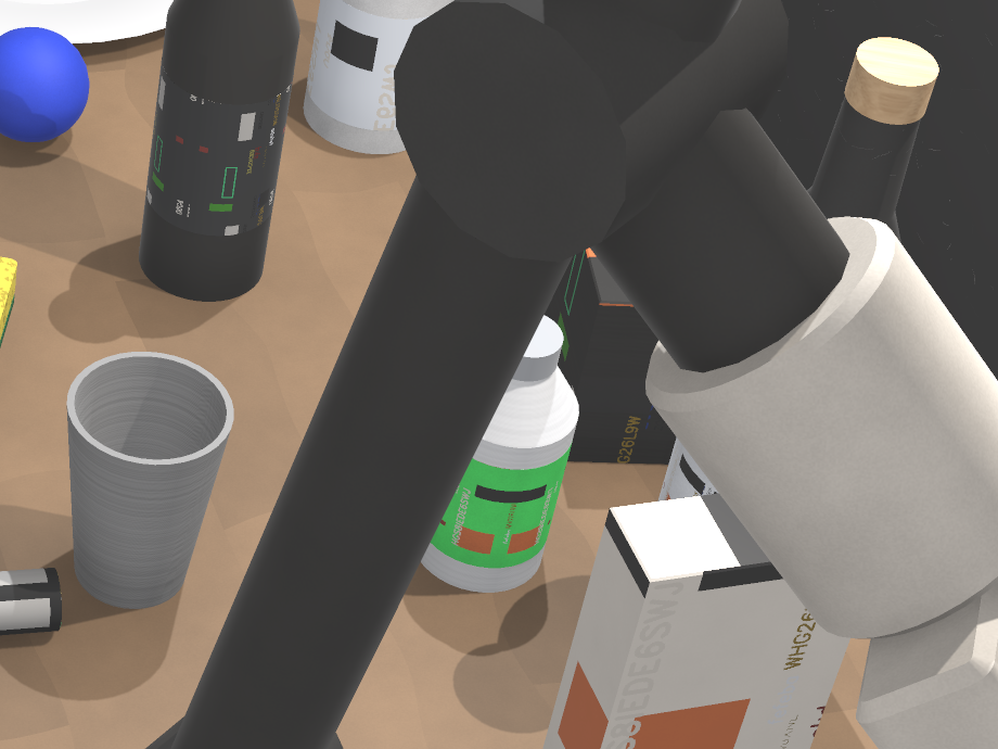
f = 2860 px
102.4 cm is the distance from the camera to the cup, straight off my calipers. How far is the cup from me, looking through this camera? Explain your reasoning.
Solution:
Distance from the camera: about 102.4 cm (from the question)
There's nothing to calculate: the depth is 102.4 cm.
